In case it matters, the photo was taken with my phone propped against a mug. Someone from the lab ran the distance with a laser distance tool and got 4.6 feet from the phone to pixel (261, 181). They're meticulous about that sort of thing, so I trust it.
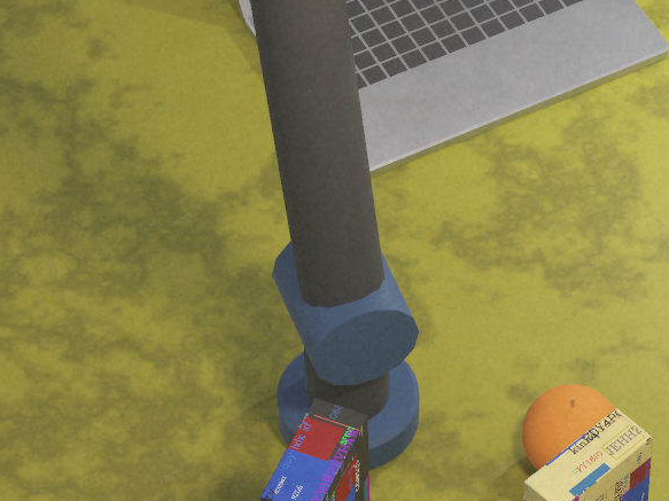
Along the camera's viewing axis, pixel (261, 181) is 4.6 feet out.
